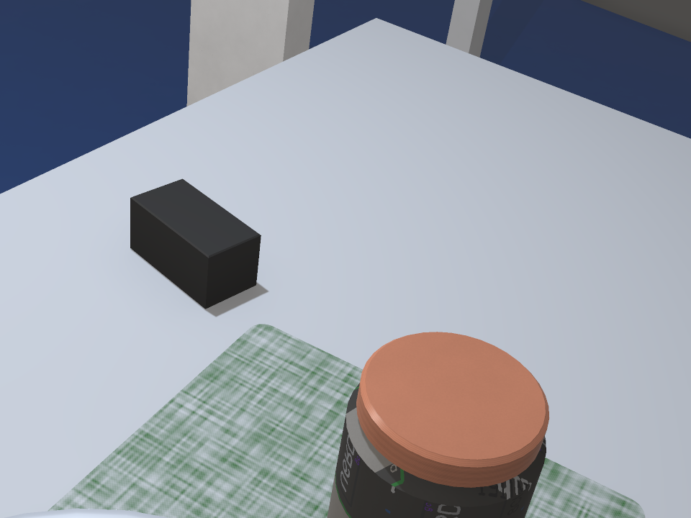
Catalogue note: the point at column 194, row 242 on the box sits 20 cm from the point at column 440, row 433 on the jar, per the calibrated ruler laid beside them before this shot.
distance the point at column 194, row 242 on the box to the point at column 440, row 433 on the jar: 20 cm
